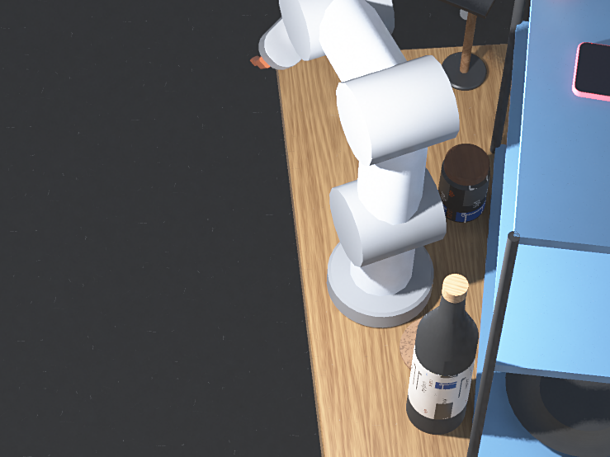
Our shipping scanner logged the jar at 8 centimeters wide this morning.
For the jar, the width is 8 centimeters.
